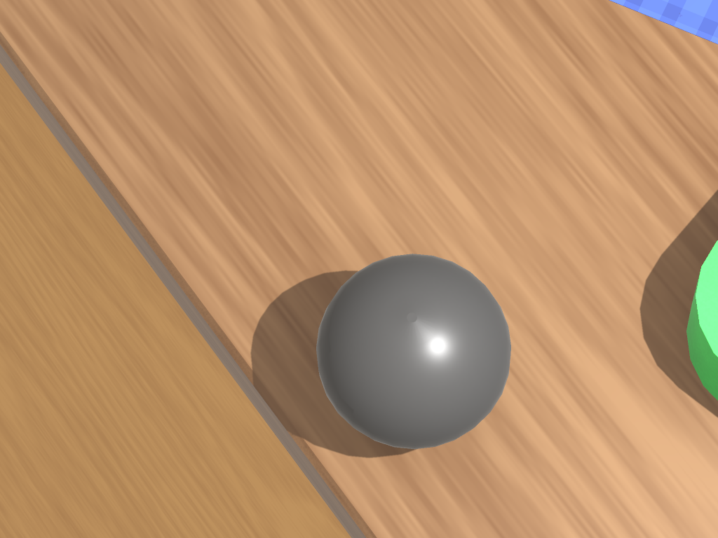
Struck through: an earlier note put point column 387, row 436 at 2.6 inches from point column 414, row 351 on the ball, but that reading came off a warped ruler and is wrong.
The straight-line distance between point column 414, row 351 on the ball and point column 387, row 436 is 1 inch.
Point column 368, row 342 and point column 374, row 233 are 2.7 inches apart.
